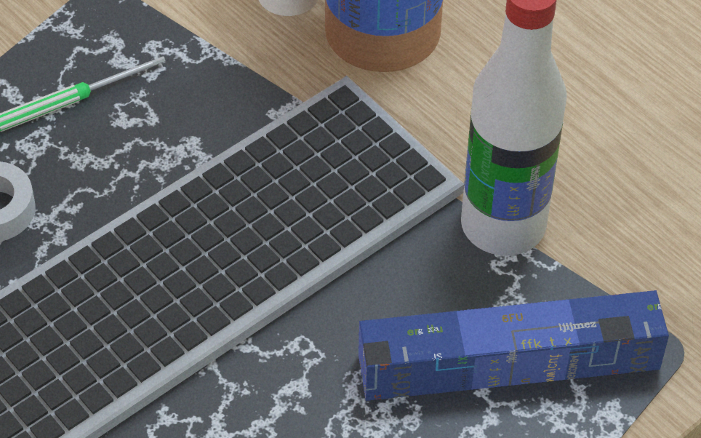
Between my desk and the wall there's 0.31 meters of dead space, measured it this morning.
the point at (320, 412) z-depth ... 1.24 meters
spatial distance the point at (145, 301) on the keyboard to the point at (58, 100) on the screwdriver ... 0.2 meters
